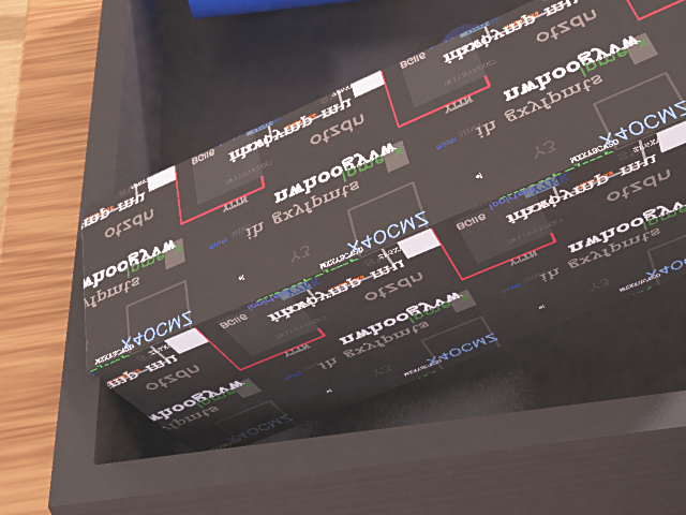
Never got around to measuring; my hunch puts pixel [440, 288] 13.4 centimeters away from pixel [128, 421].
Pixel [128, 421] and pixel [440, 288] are 11.2 centimeters apart.
